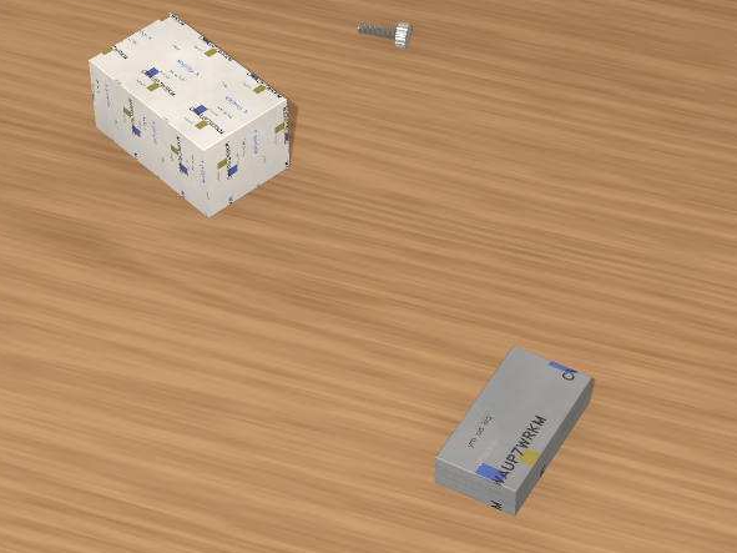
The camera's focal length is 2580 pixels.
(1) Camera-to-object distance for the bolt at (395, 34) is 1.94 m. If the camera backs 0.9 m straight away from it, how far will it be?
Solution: 2.84 m
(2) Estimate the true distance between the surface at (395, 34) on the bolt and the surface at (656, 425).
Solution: 0.41 m
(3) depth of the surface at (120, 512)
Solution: 1.65 m
